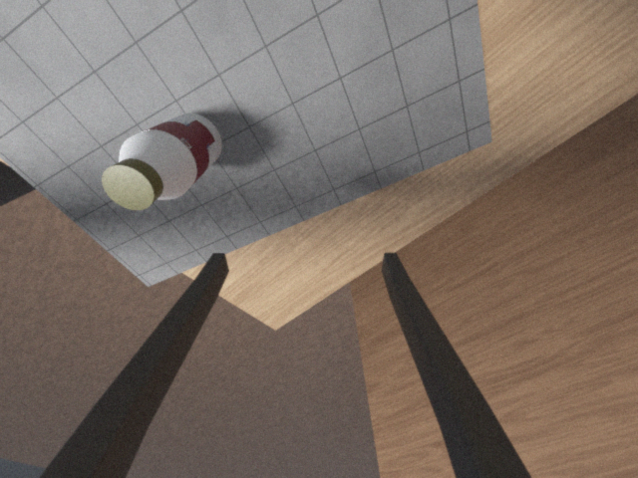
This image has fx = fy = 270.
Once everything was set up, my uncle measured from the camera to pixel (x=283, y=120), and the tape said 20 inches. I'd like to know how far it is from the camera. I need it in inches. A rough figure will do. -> Relative to the camera, pixel (x=283, y=120) sits at a depth of 20 inches.
